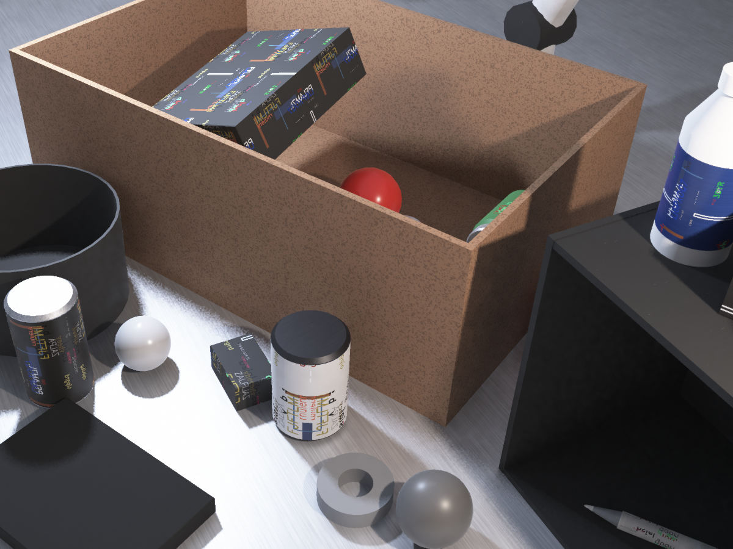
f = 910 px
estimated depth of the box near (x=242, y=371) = 904 mm
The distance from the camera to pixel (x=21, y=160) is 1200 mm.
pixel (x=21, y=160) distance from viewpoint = 1200 mm
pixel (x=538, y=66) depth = 1047 mm
